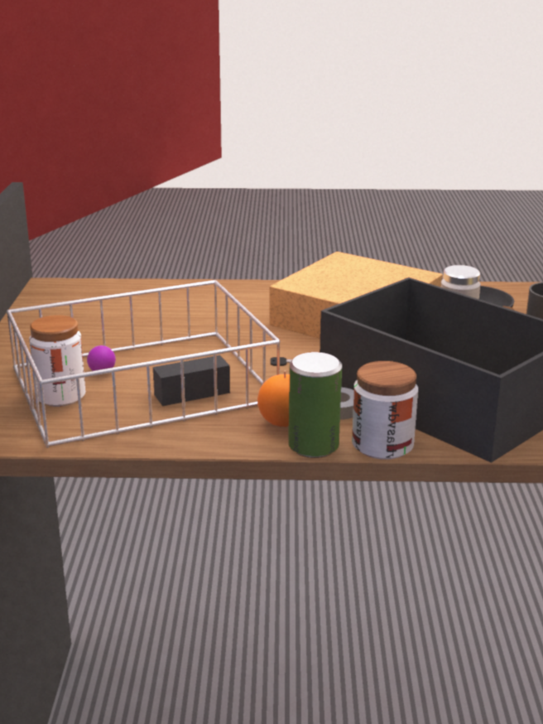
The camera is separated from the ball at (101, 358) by 142.4 cm.
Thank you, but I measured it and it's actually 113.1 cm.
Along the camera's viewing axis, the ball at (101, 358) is 113.1 cm out.
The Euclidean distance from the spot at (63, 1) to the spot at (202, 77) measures 117.5 cm.
